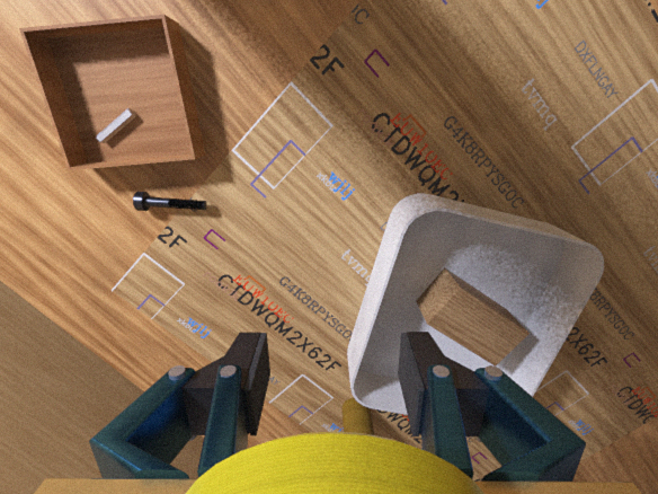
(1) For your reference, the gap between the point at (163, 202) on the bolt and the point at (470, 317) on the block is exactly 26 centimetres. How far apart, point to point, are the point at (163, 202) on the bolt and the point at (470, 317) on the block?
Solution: 26 centimetres
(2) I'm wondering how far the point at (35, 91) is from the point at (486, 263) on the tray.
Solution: around 37.8 centimetres
